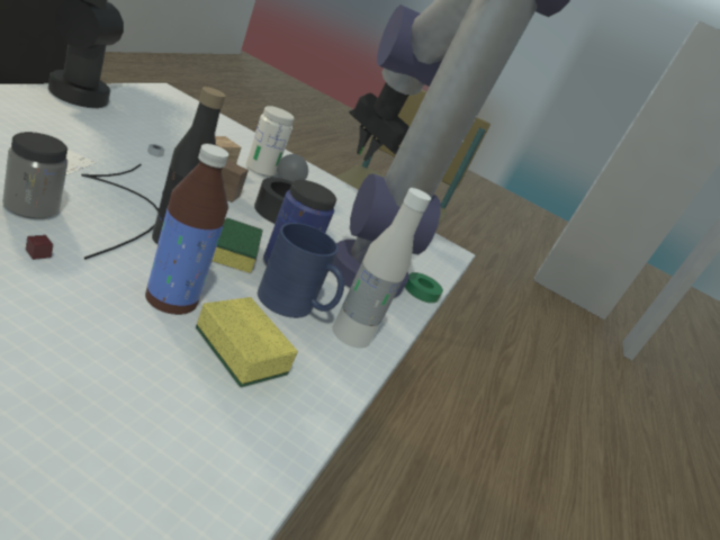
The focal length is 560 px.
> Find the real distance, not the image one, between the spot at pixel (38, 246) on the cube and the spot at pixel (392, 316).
They're about 50 cm apart.
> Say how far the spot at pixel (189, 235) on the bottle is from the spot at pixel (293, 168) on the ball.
About 54.1 cm.
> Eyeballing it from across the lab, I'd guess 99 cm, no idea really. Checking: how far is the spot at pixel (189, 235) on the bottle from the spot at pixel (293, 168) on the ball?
54.1 cm or so.
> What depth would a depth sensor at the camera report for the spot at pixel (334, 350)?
The camera is 75.9 cm from the spot at pixel (334, 350).
